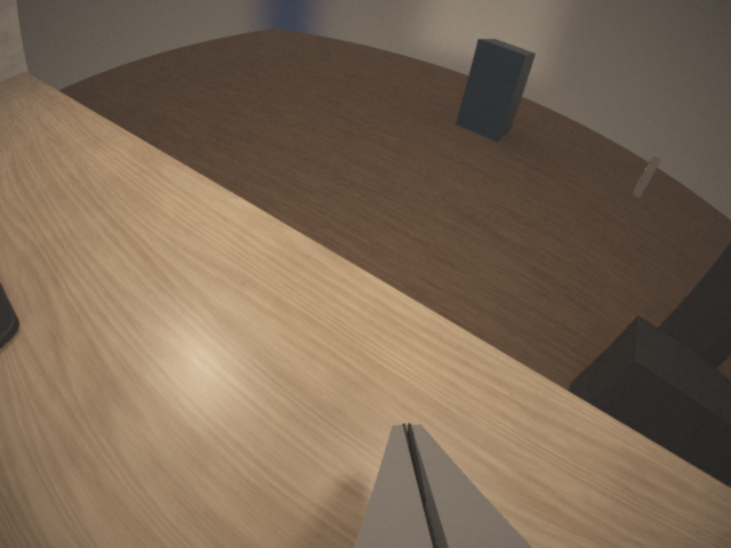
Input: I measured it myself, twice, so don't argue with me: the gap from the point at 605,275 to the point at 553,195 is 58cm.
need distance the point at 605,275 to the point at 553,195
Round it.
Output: 58cm.
